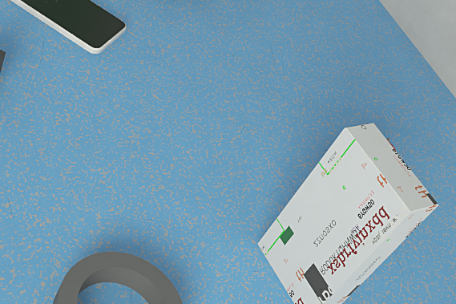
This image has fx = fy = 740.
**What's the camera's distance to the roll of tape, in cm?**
62.5

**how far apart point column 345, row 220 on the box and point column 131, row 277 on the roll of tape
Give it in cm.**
18.6

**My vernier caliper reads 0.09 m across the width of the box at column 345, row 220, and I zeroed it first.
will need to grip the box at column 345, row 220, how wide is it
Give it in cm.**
9

